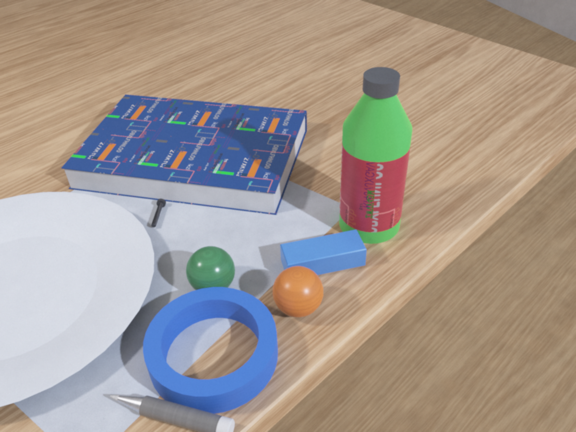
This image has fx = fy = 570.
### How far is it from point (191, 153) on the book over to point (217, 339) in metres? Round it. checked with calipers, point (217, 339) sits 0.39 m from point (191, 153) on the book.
0.39 m

